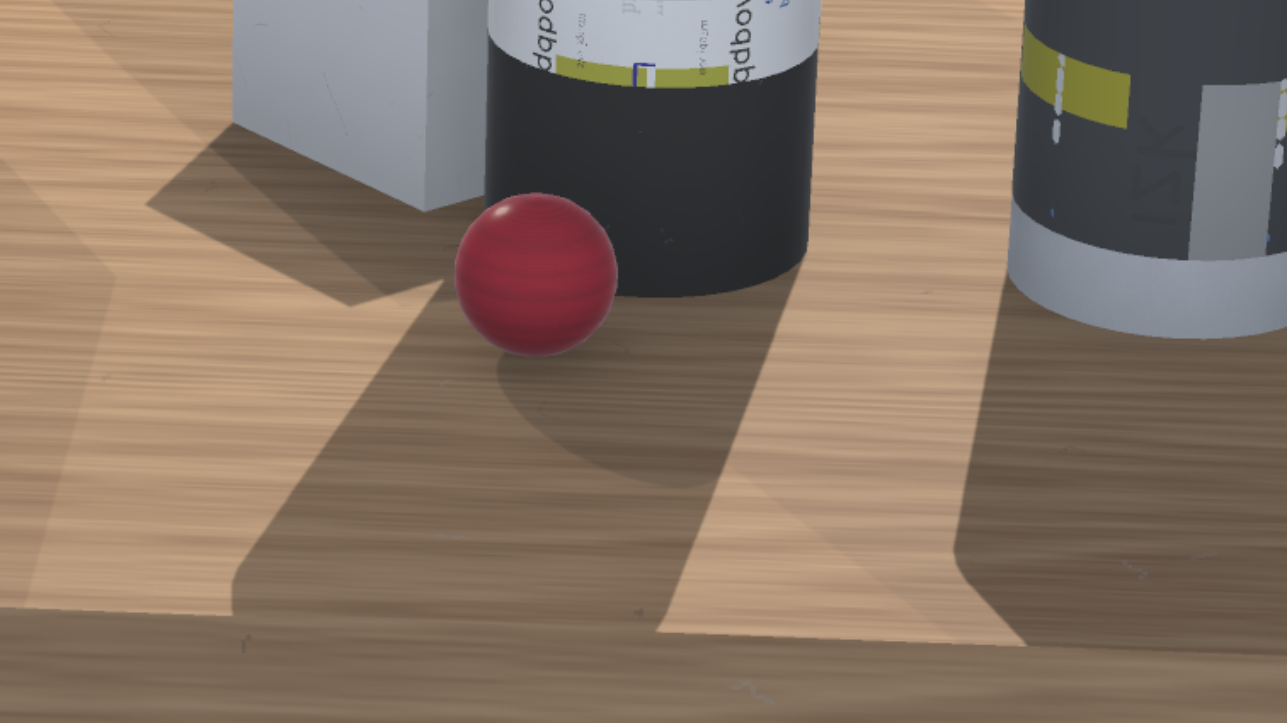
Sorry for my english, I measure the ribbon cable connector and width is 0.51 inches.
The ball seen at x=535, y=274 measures 1.1 inches across.
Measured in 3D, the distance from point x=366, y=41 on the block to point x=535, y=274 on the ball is 3.8 inches.
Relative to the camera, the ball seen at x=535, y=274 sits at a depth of 31.5 inches.
